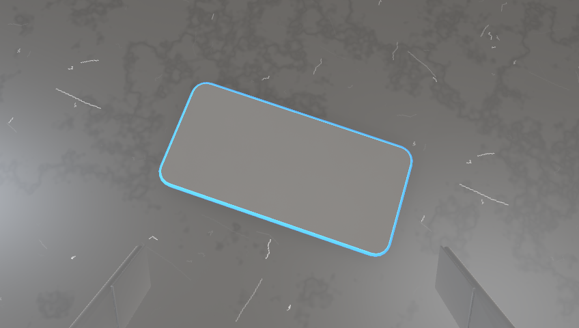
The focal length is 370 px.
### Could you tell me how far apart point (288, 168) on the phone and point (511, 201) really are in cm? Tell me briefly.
About 15.5 cm.

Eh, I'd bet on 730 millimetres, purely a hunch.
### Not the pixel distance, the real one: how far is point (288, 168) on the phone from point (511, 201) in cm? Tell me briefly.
approx 15.5 cm

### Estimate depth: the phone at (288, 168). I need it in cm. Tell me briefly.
Roughly 24.4 cm from the viewpoint.

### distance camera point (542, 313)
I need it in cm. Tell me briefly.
23.8 cm.

